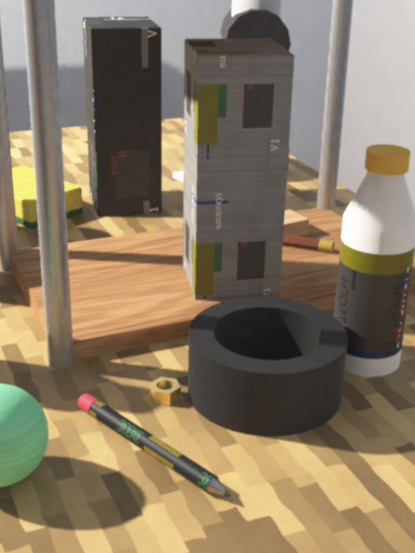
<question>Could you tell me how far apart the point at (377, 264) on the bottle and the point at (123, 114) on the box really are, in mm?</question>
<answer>382mm</answer>
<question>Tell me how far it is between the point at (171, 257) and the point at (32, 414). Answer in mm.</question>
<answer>311mm</answer>
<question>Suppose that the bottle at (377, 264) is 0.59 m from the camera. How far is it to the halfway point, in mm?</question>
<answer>295mm</answer>
